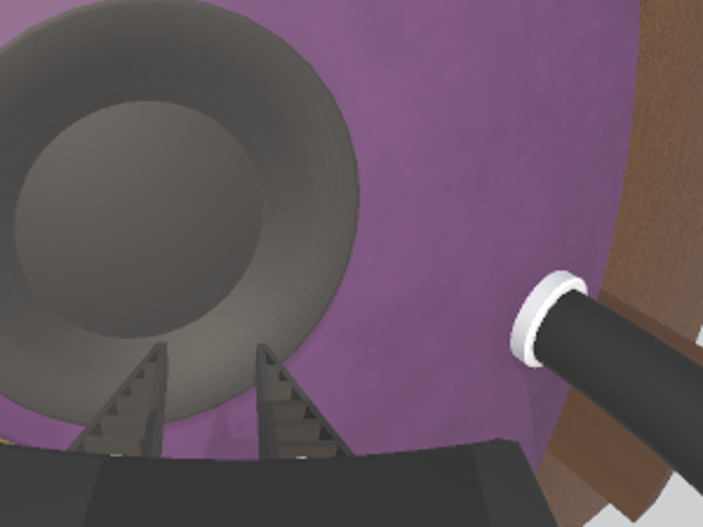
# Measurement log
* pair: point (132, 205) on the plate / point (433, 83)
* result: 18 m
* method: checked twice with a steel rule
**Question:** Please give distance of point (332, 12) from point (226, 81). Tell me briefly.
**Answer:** My estimate is 7 centimeters.

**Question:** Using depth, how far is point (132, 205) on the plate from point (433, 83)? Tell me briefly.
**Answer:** About 18.5 centimeters, going by the photo. Is 18 m a typo?

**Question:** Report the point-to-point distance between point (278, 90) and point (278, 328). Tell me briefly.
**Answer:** About 12.8 centimeters apart.

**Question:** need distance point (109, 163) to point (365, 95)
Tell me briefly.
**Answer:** It comes to 14 centimeters.

